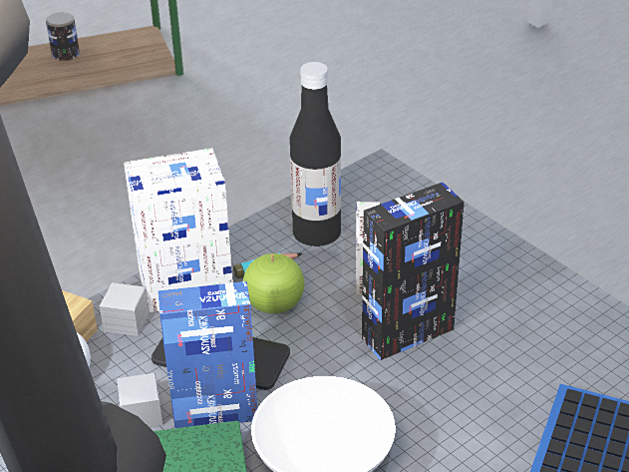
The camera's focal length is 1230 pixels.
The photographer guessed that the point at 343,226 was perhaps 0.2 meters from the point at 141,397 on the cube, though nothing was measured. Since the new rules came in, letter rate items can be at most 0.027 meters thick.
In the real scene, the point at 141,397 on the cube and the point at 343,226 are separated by 0.39 meters, point to point.
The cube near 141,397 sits 1.26 meters from the camera.
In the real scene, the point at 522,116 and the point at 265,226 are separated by 1.74 meters, point to point.
